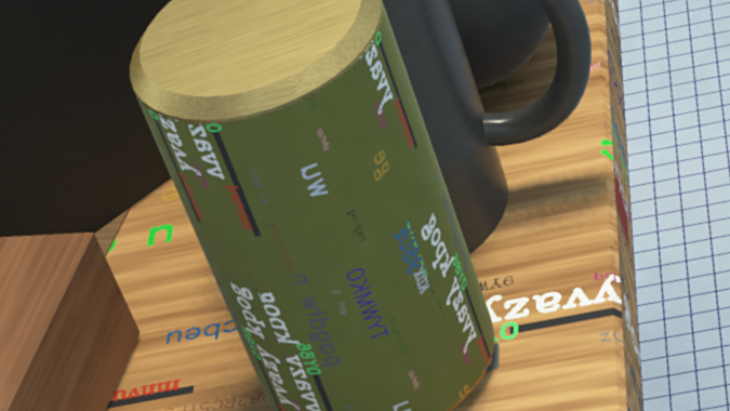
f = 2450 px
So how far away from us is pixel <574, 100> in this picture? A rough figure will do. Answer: Around 0.7m.
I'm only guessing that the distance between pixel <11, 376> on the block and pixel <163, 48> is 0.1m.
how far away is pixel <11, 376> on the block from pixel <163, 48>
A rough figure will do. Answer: I'd say 0.11m.
